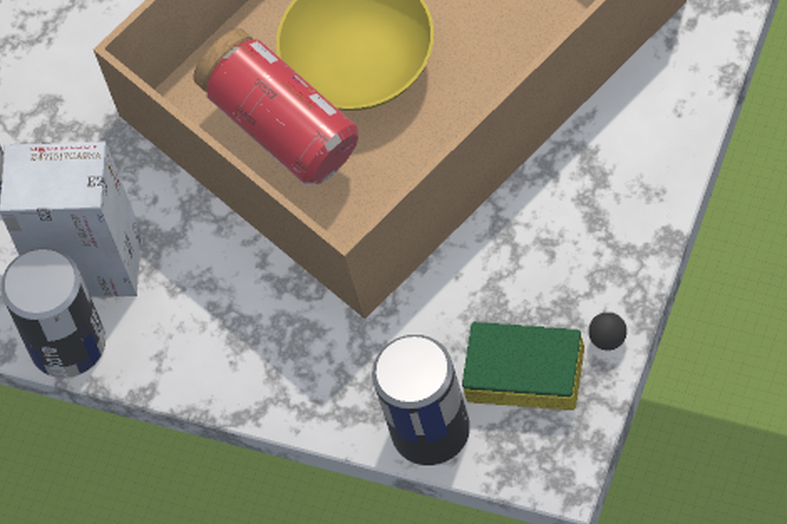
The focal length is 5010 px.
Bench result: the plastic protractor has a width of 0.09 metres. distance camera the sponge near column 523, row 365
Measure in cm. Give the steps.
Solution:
Physical size: about 6.7 cm
Endpoints: (520, 406), (526, 326)
Apparent size = sqrt((526 - 520)^2 + (406 - 326)^2) = 80 px
Depth = focal length * physical size / apparent size = 5010 * 6.7 / 80 = 419.6 cm
